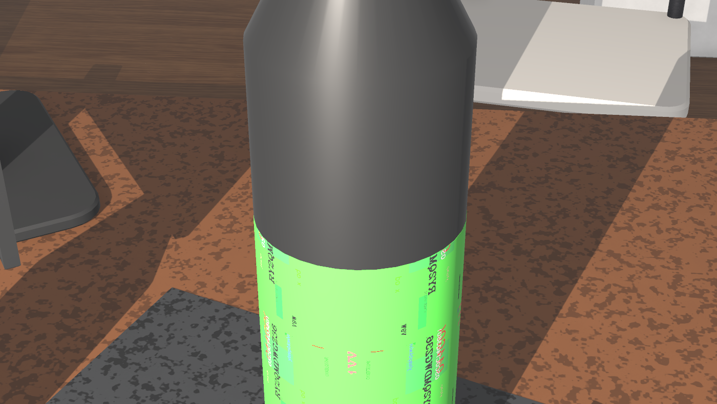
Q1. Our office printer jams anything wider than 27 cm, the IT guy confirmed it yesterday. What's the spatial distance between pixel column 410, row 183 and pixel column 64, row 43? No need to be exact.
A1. A straight line from pixel column 410, row 183 to pixel column 64, row 43 would be 281 cm long.

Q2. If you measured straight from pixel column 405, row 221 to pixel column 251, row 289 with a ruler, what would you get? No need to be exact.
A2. Going straight from pixel column 405, row 221 to pixel column 251, row 289 covers 28 cm.

